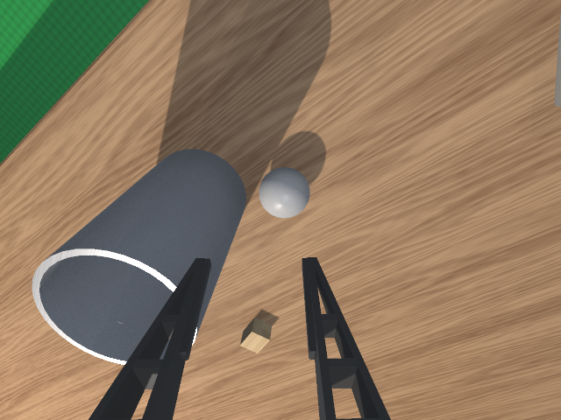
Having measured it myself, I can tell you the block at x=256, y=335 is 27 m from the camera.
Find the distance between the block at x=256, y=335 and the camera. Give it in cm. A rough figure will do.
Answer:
Roughly 27 cm. The 27 m figure must have the wrong number or unit.
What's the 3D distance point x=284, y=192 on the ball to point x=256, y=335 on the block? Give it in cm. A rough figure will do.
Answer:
15 cm
